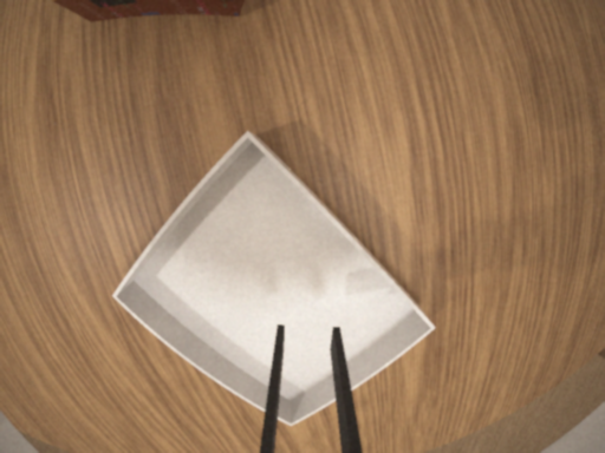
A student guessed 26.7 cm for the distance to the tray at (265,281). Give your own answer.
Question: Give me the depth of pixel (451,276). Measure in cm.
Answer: About 16.7 cm.

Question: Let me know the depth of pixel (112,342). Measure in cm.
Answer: About 17.3 cm.

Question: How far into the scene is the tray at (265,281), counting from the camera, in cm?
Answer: About 15.9 cm.

